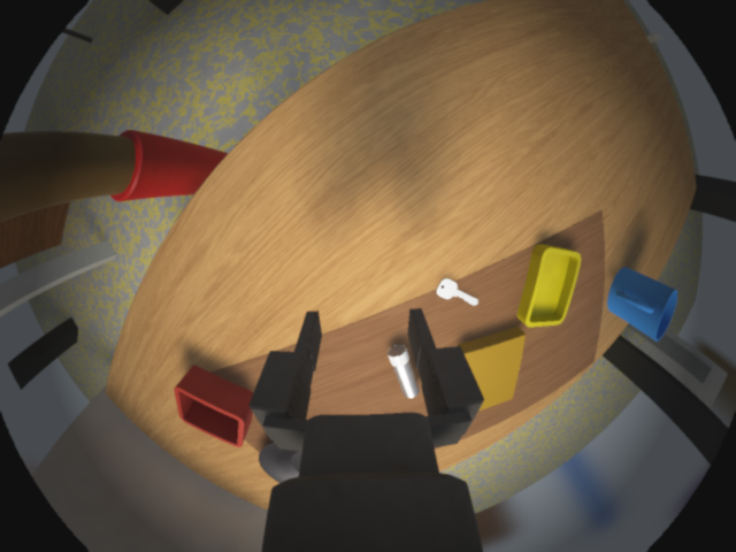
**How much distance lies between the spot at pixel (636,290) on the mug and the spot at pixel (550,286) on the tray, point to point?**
18.3 cm

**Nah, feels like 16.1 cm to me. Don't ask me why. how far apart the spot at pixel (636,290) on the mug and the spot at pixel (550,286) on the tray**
18.3 cm

